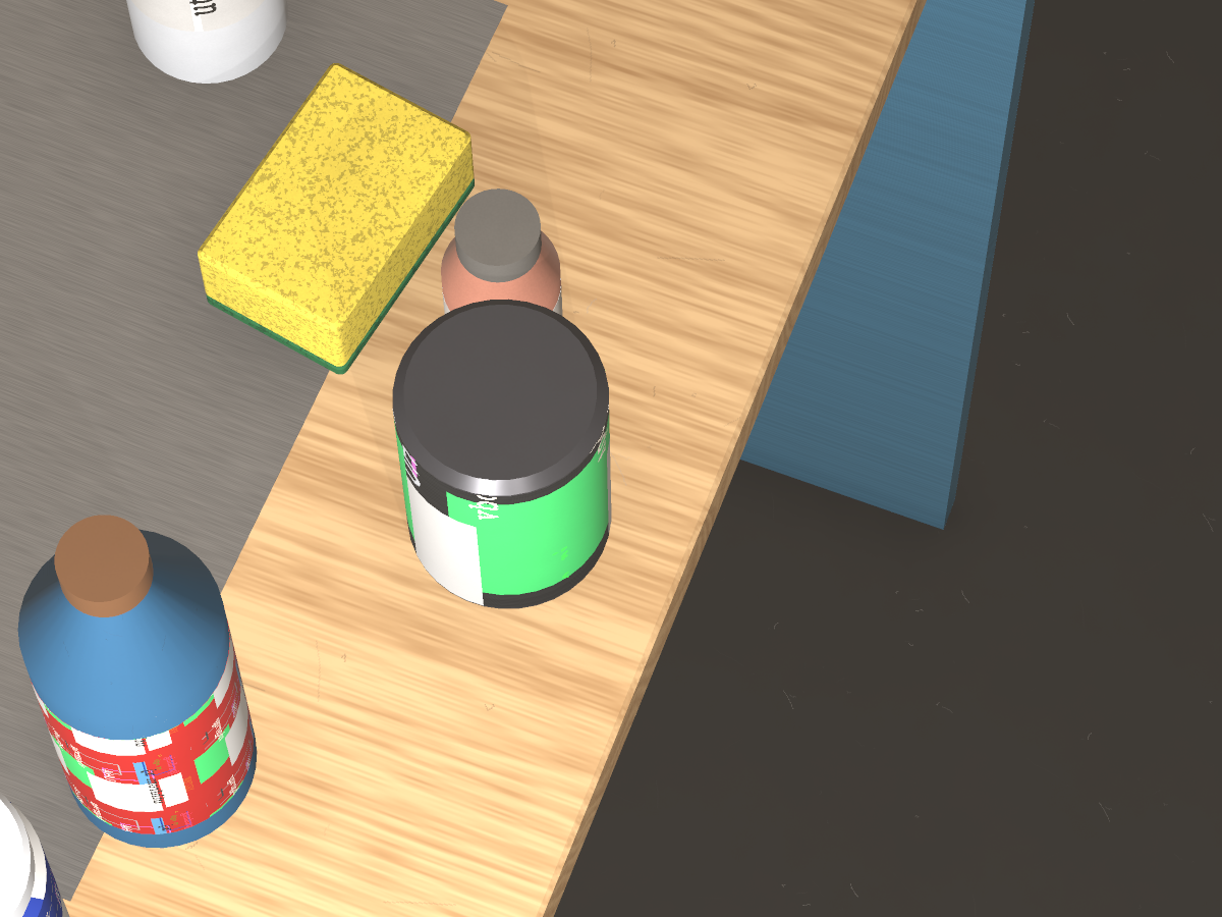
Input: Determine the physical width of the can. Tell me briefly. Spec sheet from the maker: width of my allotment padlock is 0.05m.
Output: The can: about 0.07m.
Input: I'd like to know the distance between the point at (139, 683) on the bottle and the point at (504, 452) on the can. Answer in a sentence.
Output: That's roughly 0.15m.
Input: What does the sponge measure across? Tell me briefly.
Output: Looks like 0.07m.
